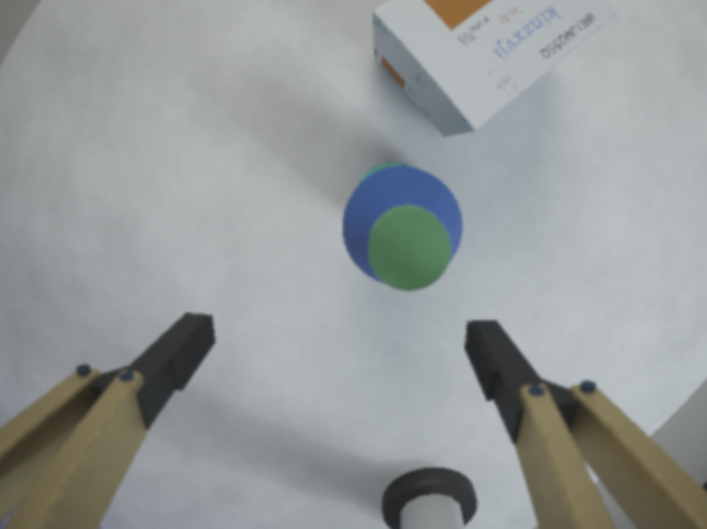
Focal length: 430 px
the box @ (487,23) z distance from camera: 6.8 inches.
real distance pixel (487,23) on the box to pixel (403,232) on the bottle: 4.5 inches.
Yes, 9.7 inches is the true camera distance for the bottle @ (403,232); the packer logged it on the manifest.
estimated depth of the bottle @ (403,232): 9.7 inches.
